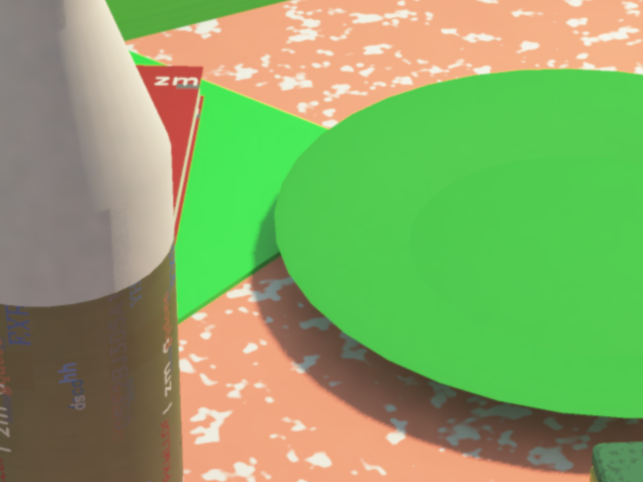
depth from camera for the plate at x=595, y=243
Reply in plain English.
Roughly 66 cm.
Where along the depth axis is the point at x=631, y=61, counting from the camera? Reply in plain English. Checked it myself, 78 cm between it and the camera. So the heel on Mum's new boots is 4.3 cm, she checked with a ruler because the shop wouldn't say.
The stated value is 78 cm.
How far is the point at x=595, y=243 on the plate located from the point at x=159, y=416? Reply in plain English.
I get 23.2 cm.
